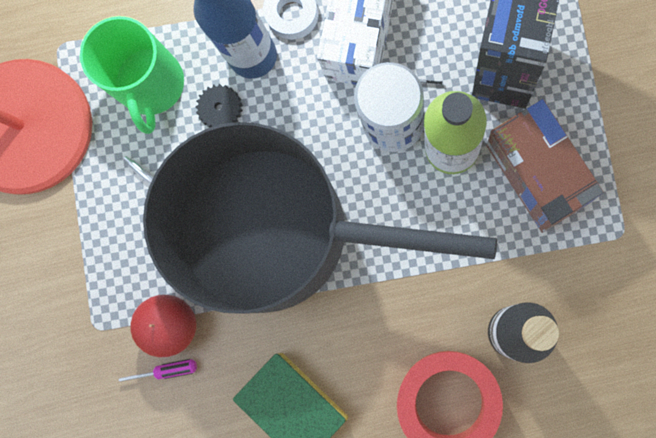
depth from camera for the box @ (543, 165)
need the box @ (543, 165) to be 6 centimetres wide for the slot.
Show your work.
Actual size ≈ 8.4 cm
Edges: (511, 185), (573, 145)
Apparent size = √((573 - 511)² + (185 - 145)²) = 74 px
Focal length ≈ 780 px
Distance = focal length × actual size / apparent size = 780 × 8.4 / 74 = 88.5 cm
